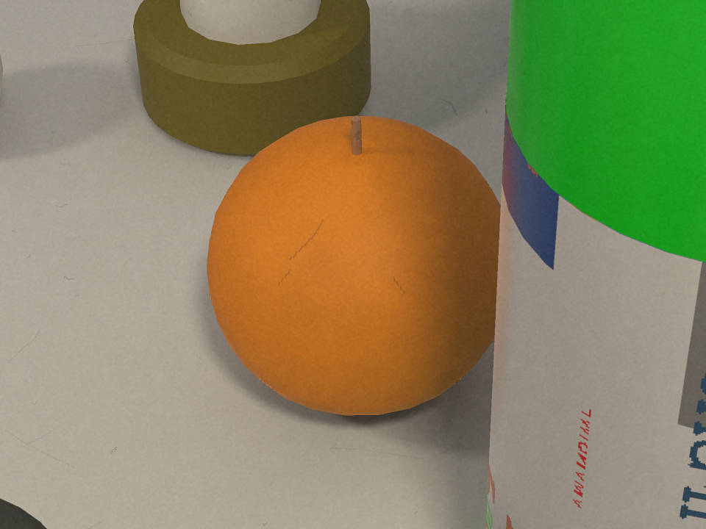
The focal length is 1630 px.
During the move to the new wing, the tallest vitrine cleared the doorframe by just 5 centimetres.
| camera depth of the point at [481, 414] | 43.9 centimetres |
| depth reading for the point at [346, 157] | 40.5 centimetres |
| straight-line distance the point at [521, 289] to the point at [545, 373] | 1.5 centimetres |
